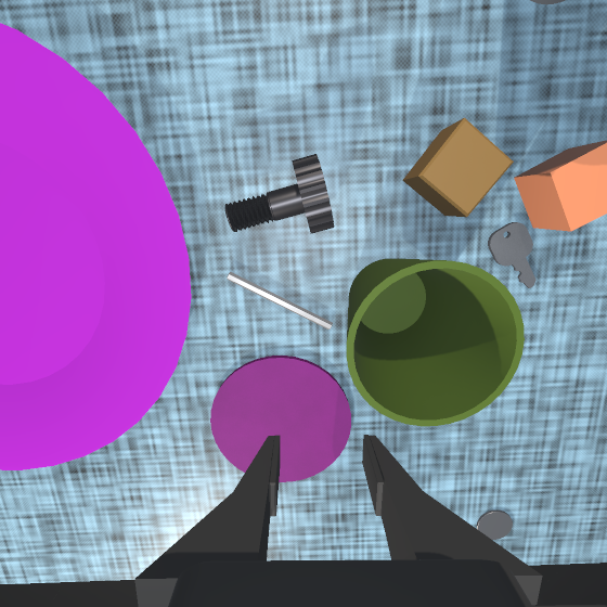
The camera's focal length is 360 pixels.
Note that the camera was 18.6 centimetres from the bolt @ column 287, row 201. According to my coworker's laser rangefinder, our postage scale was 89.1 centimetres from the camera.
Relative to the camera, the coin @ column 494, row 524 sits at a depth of 26.8 centimetres.
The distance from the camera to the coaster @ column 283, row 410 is 24.3 centimetres.
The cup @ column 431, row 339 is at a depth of 20.3 centimetres.
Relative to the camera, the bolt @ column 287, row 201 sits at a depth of 18.6 centimetres.
